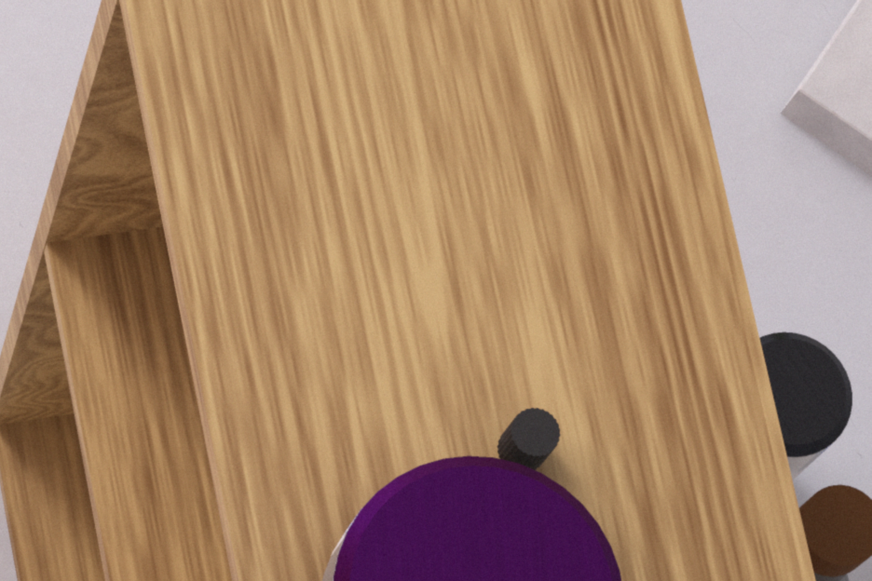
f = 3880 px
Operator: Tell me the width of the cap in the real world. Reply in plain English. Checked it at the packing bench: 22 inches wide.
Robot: About 0.6 inches, going by the photo. Is 22 inches a typo?
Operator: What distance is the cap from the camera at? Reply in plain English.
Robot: Close to 44.7 inches.
